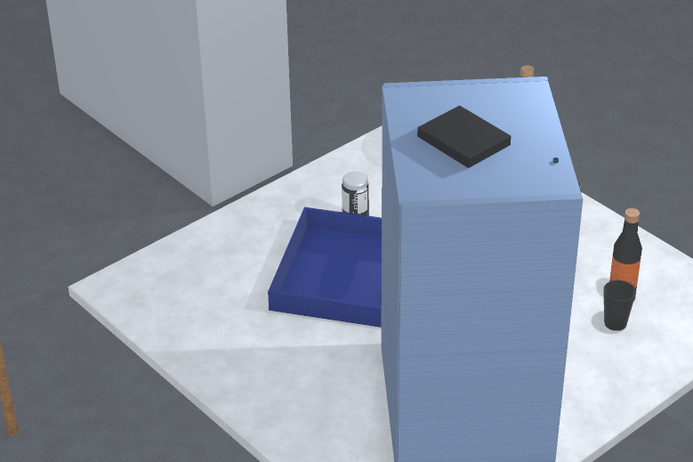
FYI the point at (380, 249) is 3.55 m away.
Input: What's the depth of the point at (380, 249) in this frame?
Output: 3.55 m
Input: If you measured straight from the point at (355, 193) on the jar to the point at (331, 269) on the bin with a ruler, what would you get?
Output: 0.18 m
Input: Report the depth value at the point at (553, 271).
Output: 2.71 m
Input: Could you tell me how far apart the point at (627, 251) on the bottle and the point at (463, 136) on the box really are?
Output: 0.73 m
